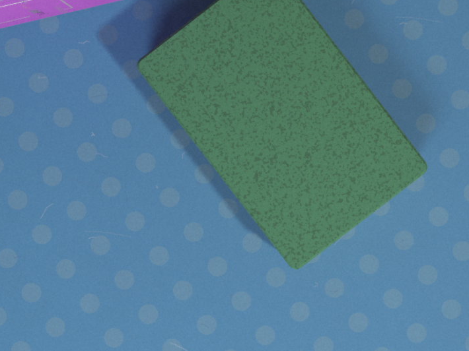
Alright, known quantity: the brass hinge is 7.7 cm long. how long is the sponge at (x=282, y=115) 10.4 cm or so.
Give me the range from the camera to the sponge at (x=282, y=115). That's 29.6 cm.
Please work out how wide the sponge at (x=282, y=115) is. Looks like 6.8 cm.
